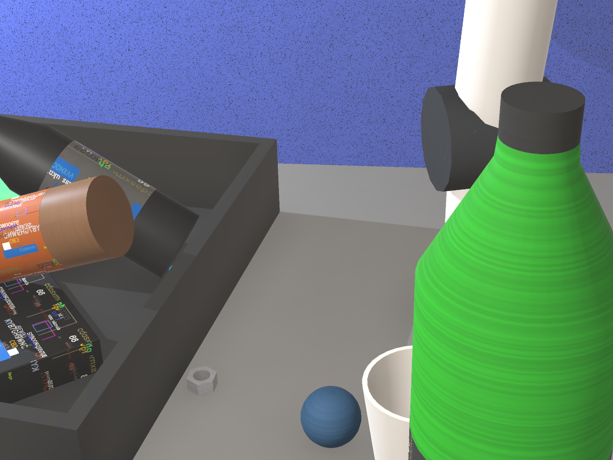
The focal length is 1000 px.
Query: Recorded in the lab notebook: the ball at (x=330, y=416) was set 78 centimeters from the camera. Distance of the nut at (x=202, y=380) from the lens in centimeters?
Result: Depth: 86.7 centimeters.
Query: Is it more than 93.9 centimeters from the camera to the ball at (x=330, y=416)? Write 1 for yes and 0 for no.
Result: 0
